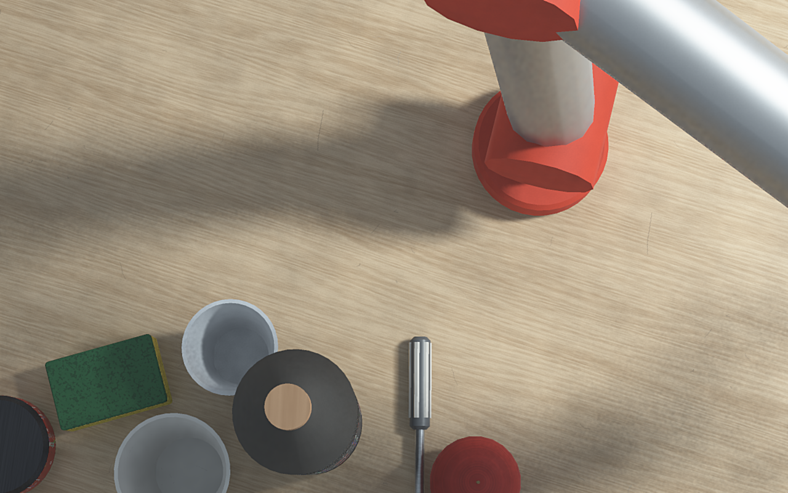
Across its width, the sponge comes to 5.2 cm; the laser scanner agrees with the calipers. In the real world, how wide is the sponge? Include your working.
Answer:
Physical size ~ 5.2 cm (given)
Answer: 5.2 cm
